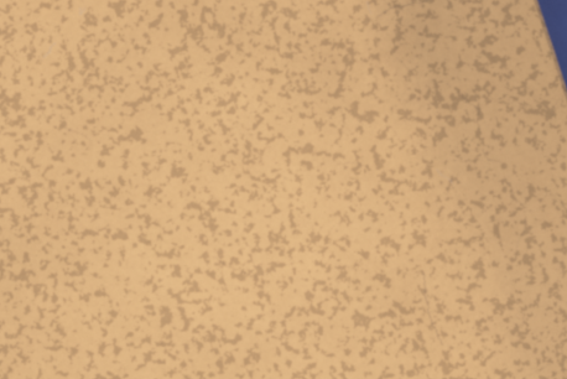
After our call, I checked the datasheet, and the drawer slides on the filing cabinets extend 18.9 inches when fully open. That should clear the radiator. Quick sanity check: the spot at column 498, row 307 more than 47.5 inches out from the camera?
No.
